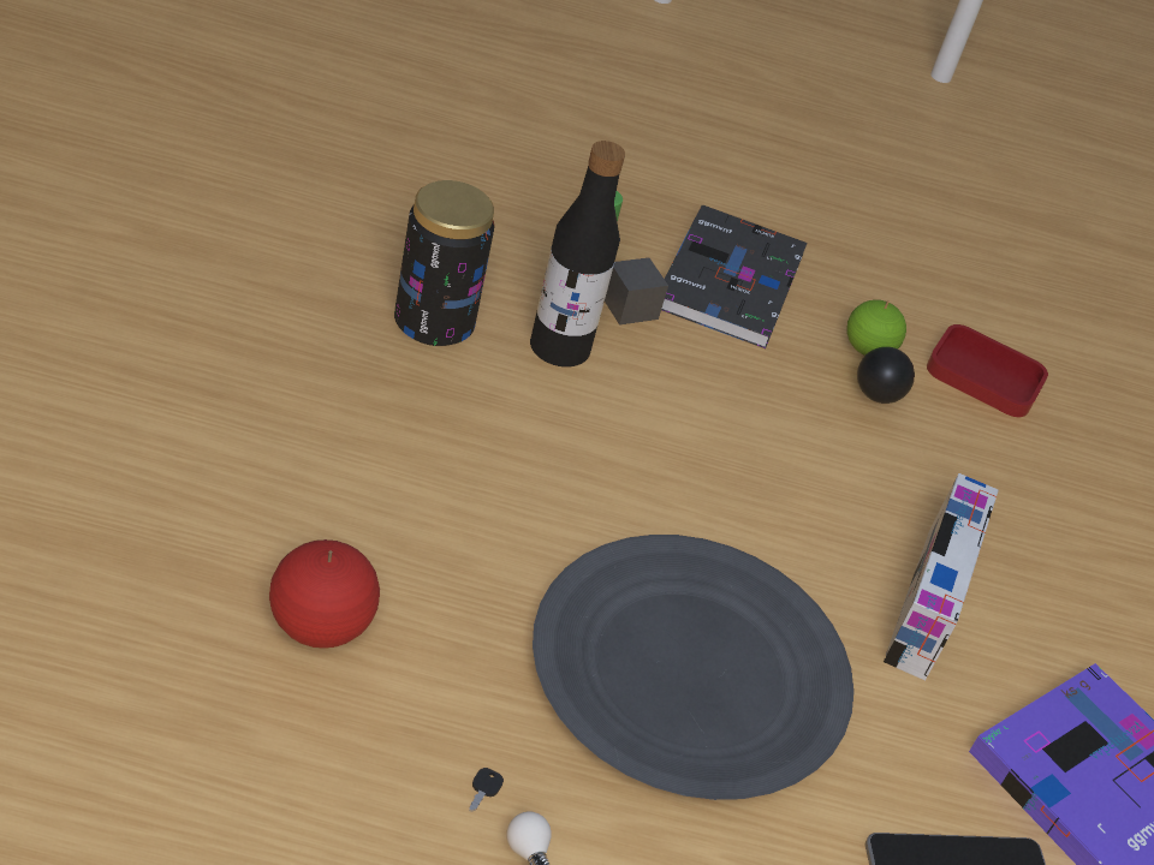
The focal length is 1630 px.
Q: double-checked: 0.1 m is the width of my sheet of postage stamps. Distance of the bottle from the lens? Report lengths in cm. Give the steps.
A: True span ≈ 5.8 cm
Endpoints: (552, 246), (614, 261)
Apparent span = √((614 - 552)² + (261 - 246)²) = 64 px
Distance = focal length × true span / apparent span = 1630 × 5.8 / 64 = 147.7 cm
